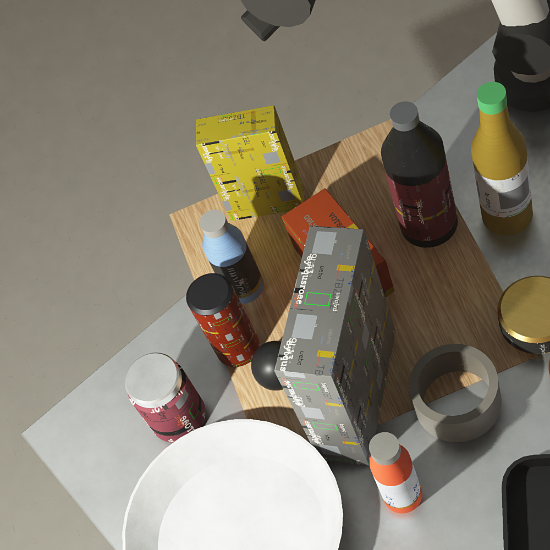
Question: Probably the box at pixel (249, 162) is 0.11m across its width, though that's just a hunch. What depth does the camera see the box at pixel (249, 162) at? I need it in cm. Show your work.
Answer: True size ~ 9.9 cm
Opposite edges: (211, 176), (289, 148)
Apparent size = sqrt((289 - 211)**2 + (176 - 148)**2) = 83 px
Focal length ~ 1280 px
Depth = focal length * true size / apparent size = 1280 * 9.9 / 83 = 152.7 cm
